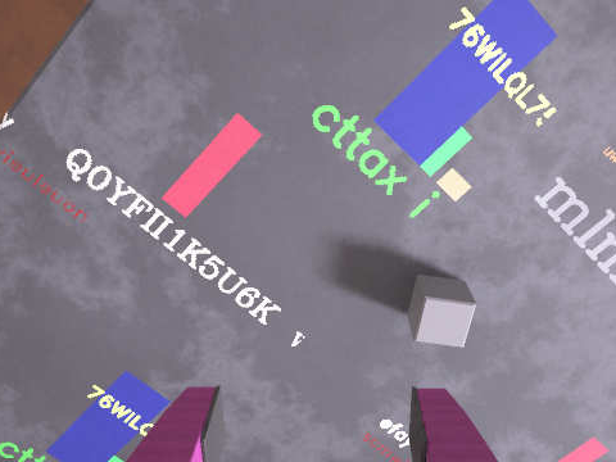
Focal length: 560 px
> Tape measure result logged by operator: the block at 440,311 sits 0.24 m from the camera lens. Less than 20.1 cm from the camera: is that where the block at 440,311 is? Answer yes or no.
No
